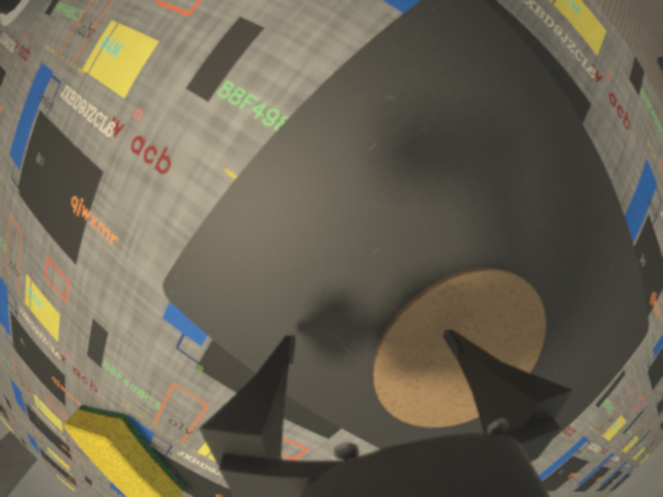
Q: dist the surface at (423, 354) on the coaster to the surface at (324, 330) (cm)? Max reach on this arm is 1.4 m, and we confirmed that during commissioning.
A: Around 4.9 cm.
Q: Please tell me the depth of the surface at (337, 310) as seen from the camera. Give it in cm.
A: I'd estimate 12.4 cm.
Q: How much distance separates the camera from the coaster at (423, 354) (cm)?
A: That's 12.5 cm.
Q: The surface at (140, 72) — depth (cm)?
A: About 9.7 cm from the camera.
